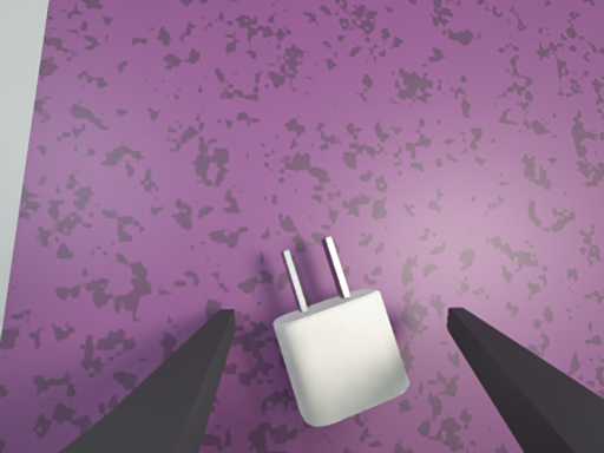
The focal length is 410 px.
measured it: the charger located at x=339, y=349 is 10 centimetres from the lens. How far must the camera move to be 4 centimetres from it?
6 centimetres
